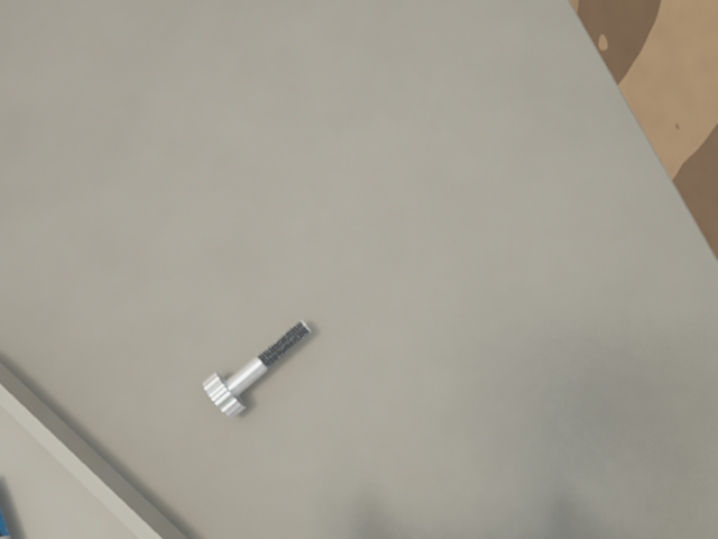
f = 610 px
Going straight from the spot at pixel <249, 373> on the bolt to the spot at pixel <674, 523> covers 17cm.
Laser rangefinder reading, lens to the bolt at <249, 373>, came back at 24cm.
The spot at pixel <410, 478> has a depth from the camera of 24cm.
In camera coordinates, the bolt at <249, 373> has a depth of 24cm.
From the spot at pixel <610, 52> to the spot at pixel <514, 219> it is 72cm.
